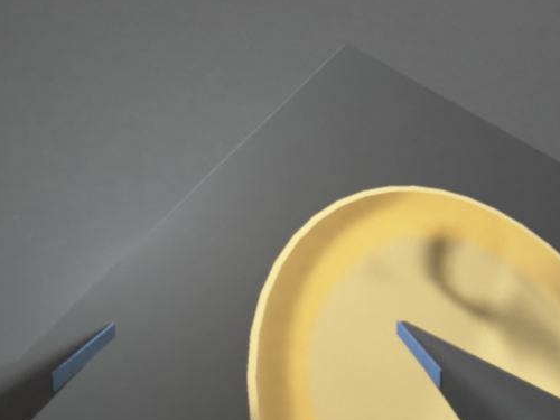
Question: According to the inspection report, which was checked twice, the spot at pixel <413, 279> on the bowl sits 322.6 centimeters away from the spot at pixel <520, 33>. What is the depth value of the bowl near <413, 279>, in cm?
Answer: approx. 27 cm

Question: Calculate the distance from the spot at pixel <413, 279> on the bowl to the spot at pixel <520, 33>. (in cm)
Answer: 322.6 cm

